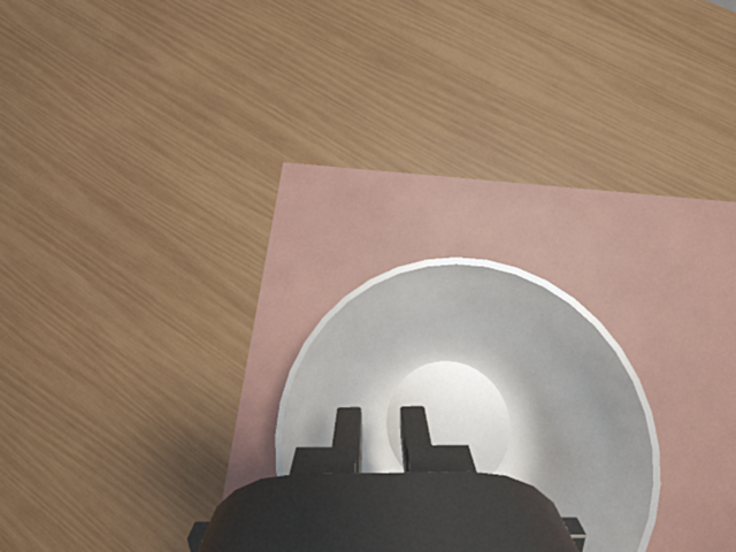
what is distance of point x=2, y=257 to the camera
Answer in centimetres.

27.5 centimeters or so.

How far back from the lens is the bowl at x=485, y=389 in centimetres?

Depth: 23.2 centimeters.

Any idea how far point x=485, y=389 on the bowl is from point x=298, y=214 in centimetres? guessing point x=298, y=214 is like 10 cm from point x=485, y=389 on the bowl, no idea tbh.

Looks like 16.6 centimeters.

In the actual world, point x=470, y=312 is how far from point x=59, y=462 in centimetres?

Roughly 27.4 centimeters in a straight line.

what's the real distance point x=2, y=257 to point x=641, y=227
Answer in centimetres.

It comes to 43.8 centimeters.

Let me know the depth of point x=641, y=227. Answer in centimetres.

25 centimeters, roughly.

